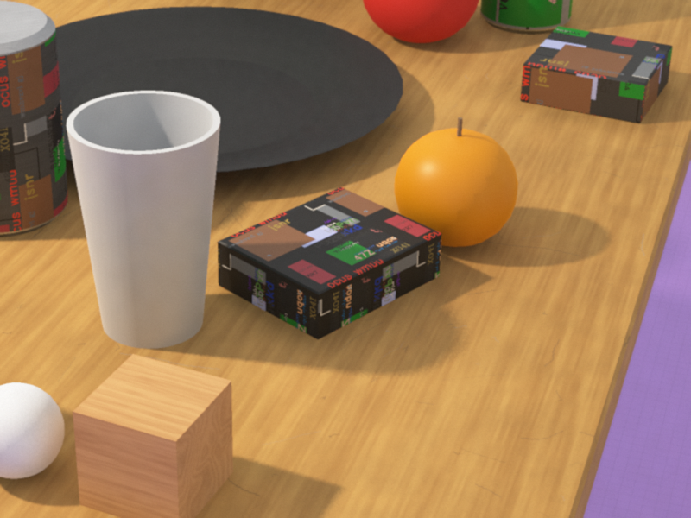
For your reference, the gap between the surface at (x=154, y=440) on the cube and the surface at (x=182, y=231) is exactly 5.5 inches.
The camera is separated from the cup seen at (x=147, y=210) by 28.4 inches.
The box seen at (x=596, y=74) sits 39.8 inches from the camera.
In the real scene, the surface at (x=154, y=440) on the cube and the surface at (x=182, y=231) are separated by 5.5 inches, point to point.
